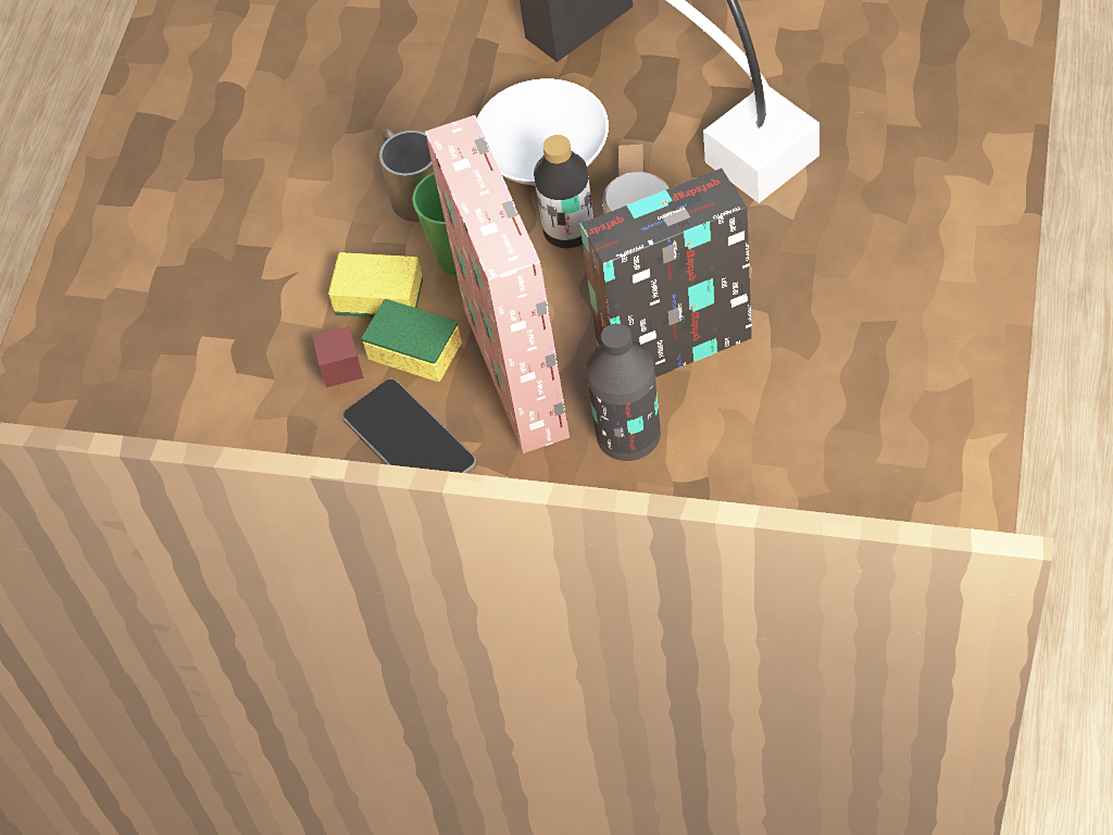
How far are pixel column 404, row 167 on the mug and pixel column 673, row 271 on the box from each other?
0.44 metres
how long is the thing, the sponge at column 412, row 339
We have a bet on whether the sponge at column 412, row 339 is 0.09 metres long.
0.1 metres
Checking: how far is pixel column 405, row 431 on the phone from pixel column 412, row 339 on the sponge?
0.1 metres
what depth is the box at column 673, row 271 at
2.18 metres
